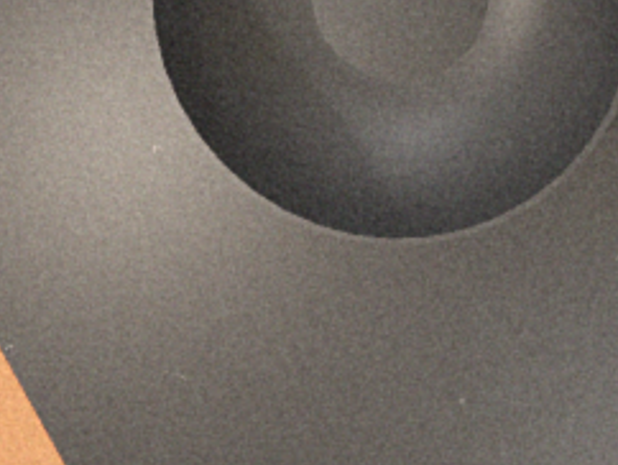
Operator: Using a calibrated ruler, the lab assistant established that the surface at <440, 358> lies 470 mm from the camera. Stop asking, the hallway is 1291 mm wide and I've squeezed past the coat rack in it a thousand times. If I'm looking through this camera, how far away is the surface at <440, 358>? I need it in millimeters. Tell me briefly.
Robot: Seen from the camera, the surface at <440, 358> lies at a depth of 470 mm.
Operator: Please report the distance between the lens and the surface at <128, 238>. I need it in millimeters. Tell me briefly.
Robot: The surface at <128, 238> has a depth from the camera of 469 mm.
